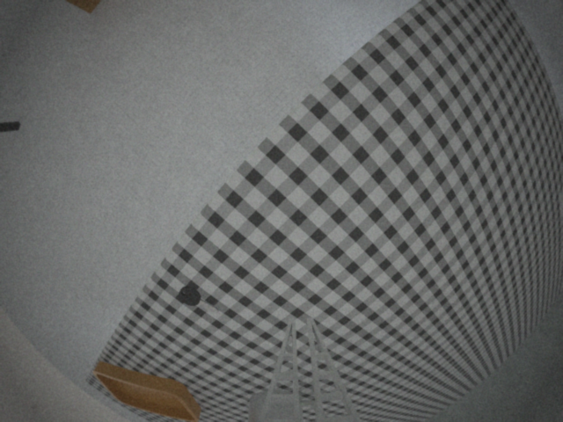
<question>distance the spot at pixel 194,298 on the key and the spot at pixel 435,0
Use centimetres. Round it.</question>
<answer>About 34 cm, straight-line.</answer>
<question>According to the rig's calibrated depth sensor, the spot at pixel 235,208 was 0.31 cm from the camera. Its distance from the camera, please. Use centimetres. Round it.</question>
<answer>0.31 cm can't be right. It looks like about 16 cm.</answer>
